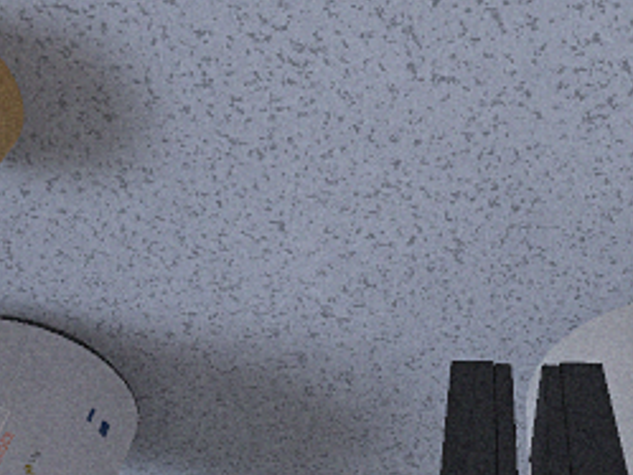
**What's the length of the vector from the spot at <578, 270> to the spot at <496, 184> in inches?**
1.3

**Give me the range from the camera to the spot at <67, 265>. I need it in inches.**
9.2

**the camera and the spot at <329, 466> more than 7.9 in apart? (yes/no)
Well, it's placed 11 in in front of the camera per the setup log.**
yes

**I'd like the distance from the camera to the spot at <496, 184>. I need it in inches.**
7.8

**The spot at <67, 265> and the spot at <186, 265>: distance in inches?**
1.3

